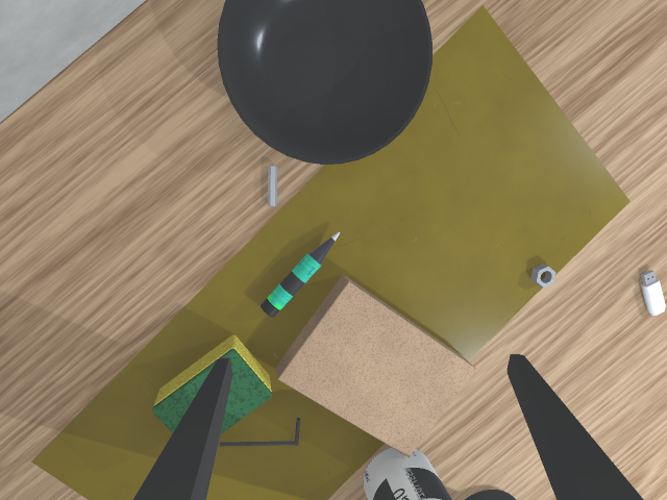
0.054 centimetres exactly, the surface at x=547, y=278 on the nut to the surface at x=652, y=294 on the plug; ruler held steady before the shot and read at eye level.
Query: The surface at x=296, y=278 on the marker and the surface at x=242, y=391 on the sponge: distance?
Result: Roughly 10.8 centimetres
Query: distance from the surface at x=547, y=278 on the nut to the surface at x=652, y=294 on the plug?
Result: That 0.054 centimetres doesn't fit this picture. I'd estimate 12.2 centimetres.
